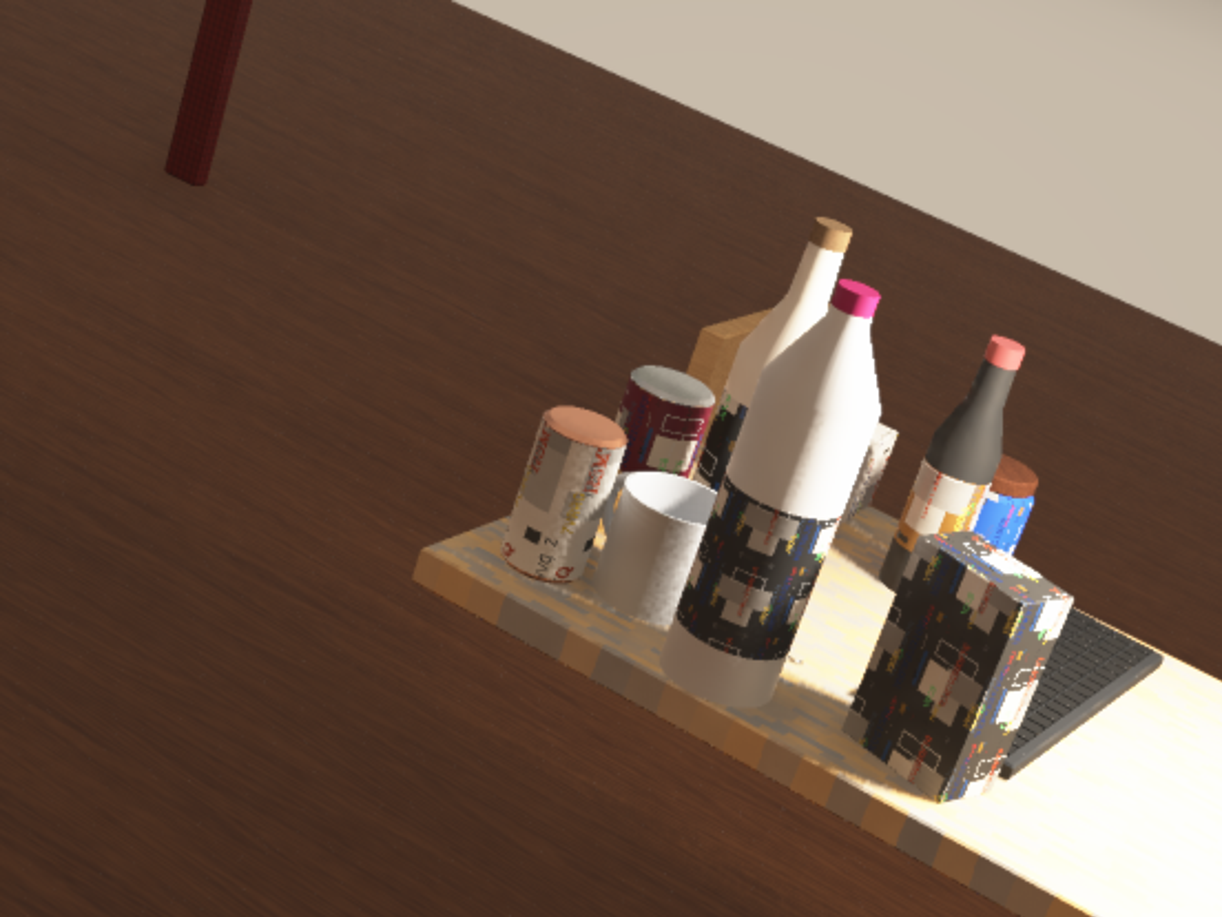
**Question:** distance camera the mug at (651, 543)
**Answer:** 1.71 m

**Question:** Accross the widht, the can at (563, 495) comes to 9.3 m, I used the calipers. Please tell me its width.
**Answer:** It looks closer to 0.06 m, so I'd double-check that 9.3 m.

